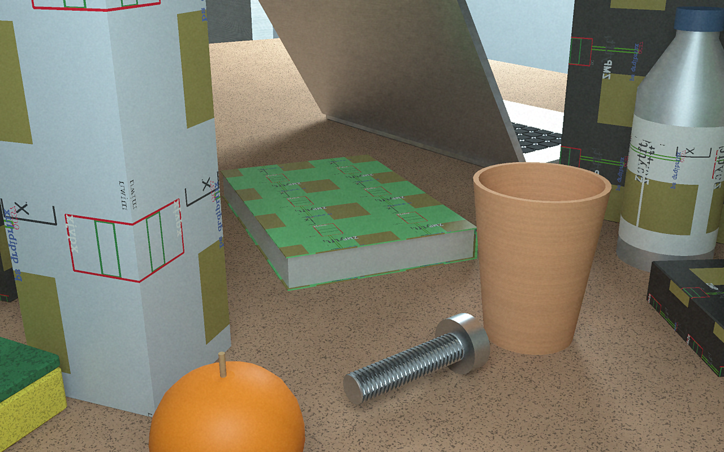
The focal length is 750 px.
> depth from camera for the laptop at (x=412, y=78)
0.733 m
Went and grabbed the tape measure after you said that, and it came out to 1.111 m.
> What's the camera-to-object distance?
1.111 m
